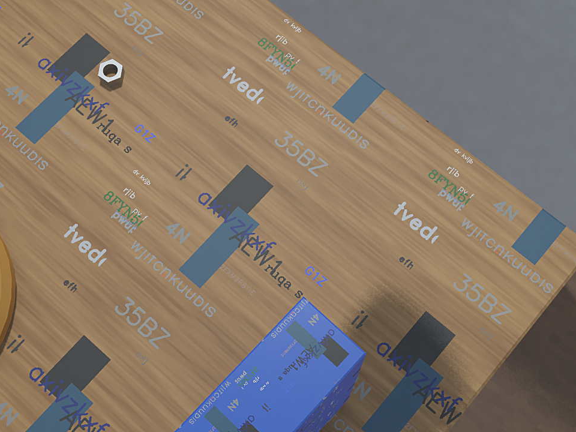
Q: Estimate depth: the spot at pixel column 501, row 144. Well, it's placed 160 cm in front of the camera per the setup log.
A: 160 cm
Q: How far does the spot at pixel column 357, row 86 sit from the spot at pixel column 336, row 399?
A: 32.4 cm
